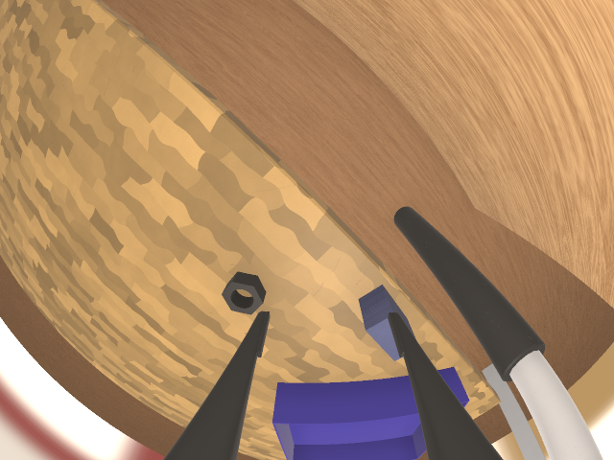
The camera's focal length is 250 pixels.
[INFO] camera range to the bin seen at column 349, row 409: 9.2 in
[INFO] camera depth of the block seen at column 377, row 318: 7.3 in
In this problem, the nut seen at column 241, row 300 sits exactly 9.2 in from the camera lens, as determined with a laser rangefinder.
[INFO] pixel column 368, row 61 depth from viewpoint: 27.6 in
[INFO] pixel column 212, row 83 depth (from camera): 30.4 in
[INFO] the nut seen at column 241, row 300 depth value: 9.2 in
